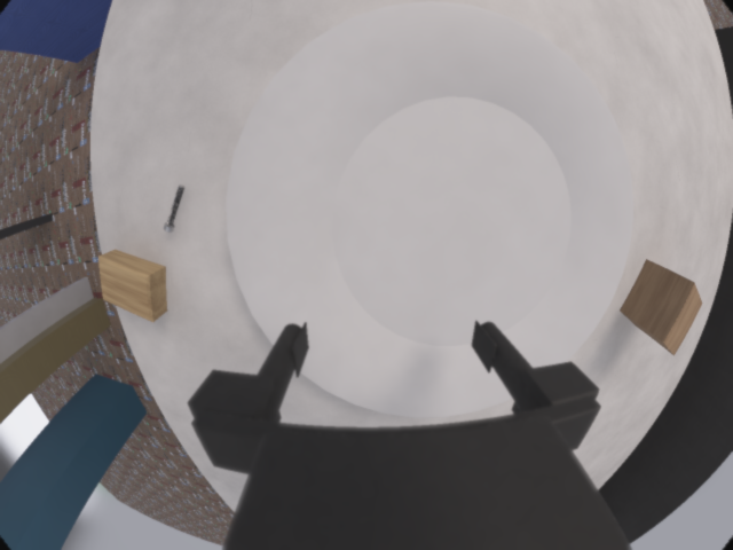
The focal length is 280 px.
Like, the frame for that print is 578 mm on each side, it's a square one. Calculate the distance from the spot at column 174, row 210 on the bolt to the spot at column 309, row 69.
About 96 mm
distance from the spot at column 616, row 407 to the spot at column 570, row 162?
About 265 mm
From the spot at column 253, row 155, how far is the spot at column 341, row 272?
About 67 mm
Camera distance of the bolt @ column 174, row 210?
About 120 mm
